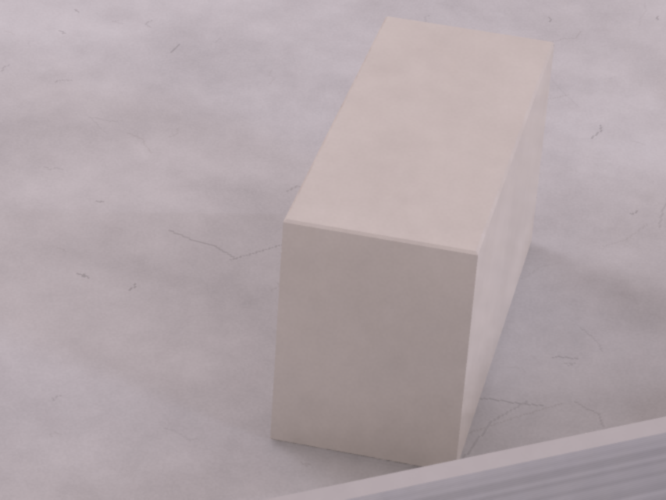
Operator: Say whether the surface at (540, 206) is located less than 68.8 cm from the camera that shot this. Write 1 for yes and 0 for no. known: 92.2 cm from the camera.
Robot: 0
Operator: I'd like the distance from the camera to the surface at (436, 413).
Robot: 77 cm.
